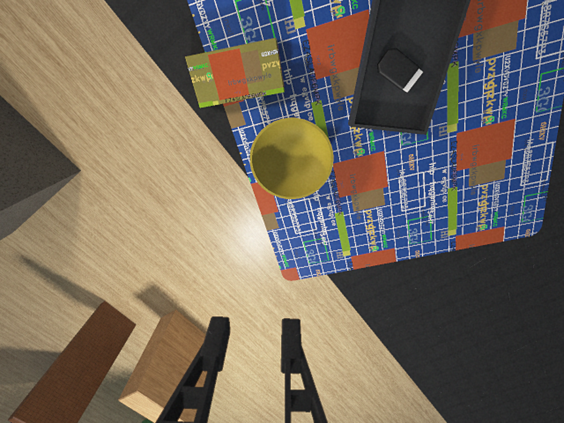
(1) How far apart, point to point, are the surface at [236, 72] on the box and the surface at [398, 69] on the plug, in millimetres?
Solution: Just about 181 millimetres.
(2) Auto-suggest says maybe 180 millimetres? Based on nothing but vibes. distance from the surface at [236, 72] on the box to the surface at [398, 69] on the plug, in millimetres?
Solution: 181 millimetres or so.
